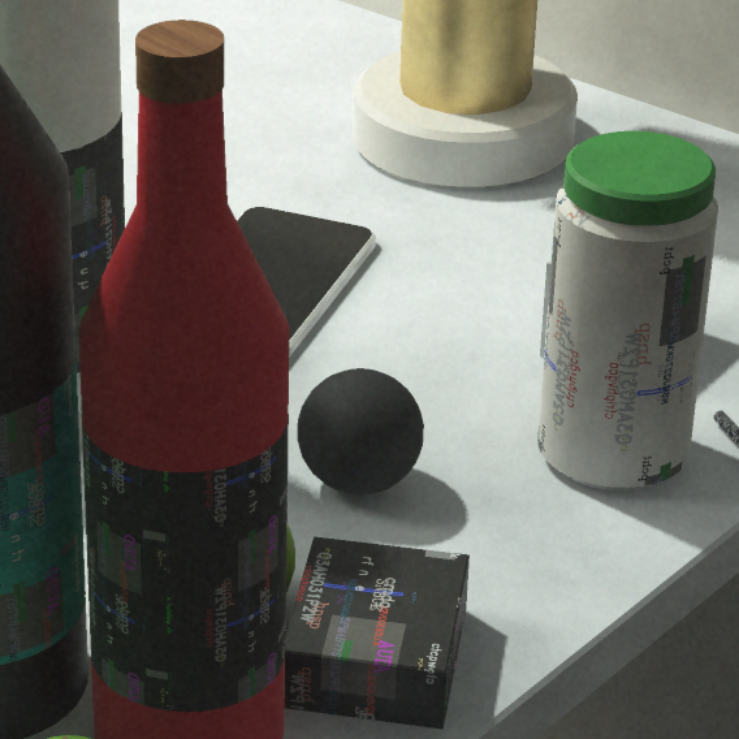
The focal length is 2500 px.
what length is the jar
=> I'd put the jar at 15.9 centimetres.
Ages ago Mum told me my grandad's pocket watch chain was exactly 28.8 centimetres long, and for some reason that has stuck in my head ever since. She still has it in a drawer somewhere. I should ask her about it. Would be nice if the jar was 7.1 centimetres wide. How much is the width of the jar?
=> I'd estimate 6.7 centimetres.
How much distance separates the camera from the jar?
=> It's roughly 106.9 centimetres from the lens.
